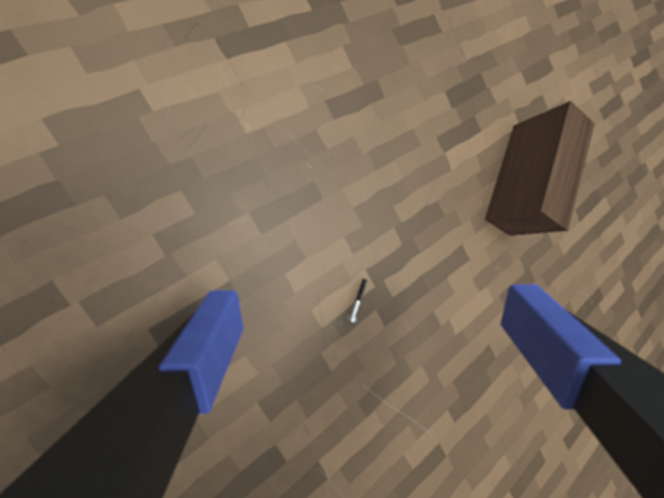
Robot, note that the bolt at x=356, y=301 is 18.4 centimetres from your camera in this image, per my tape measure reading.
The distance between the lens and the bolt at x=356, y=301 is 18.4 centimetres.
